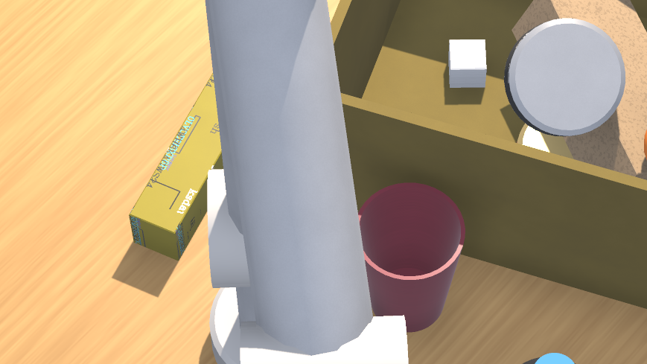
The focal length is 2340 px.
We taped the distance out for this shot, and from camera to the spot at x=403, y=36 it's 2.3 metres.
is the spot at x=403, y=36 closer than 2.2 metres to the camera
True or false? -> false
